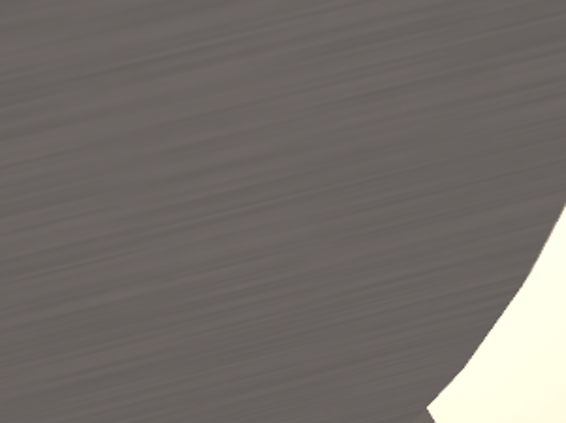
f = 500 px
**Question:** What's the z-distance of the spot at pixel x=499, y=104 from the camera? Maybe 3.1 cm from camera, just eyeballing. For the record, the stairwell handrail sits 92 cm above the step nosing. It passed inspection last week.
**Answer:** I'd say 2.4 cm.

